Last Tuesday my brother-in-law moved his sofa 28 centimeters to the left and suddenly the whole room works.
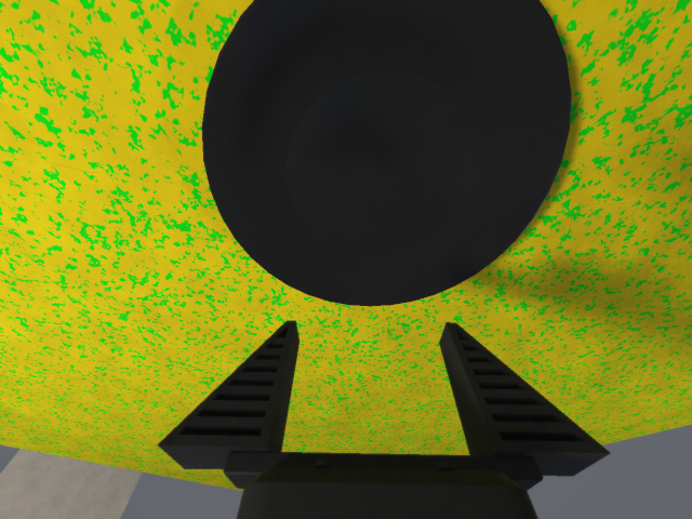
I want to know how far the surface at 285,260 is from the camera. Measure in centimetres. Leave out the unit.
25.3
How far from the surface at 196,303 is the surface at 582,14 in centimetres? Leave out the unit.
40.1
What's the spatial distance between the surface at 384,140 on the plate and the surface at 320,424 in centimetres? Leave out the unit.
53.6
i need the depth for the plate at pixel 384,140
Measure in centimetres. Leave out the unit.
19.9
